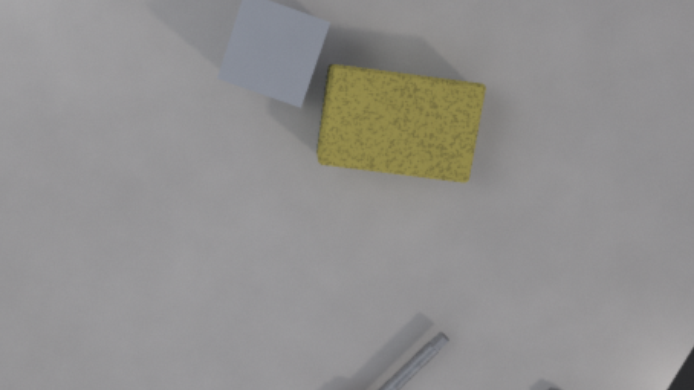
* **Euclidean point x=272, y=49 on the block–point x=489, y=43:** 13.4 centimeters
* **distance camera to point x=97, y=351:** 38.2 centimeters
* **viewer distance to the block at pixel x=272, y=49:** 30.4 centimeters
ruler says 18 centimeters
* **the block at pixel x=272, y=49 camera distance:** 18 centimeters
